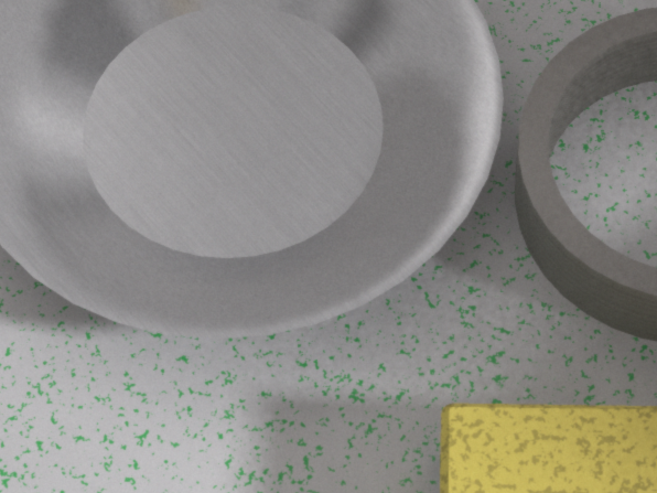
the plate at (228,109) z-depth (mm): 634
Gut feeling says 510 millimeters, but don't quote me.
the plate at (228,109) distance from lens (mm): 634
